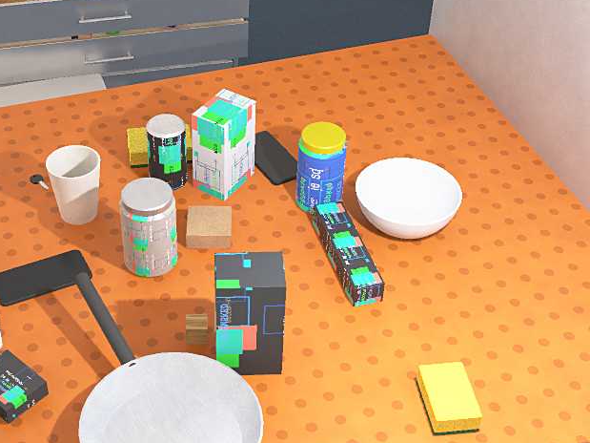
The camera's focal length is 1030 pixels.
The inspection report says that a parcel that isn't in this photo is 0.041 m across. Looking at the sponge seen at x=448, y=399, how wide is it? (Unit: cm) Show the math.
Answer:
Distance ≈ 139.1 cm
Opposite edges: (424, 407), (472, 391)
Apparent size = √((472 - 424)² + (407 - 391)²) = 51 px
True size = distance · apparent size / focal length = 139.1 · 51 / 1030 = 6.9 cm
